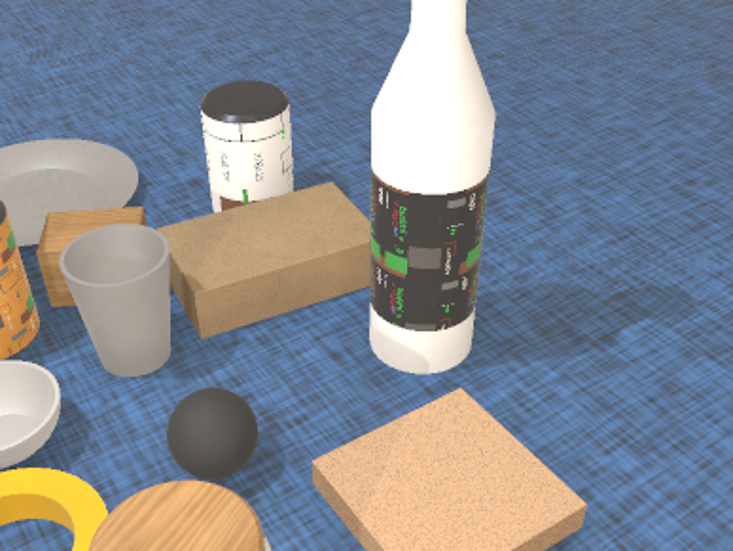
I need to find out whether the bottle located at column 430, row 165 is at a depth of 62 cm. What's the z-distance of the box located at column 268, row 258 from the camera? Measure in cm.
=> The z-distance from the camera to the box located at column 268, row 258 is 66.7 cm.
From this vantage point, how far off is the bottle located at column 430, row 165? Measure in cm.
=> Seen from the camera, the bottle located at column 430, row 165 lies at a depth of 52.9 cm.
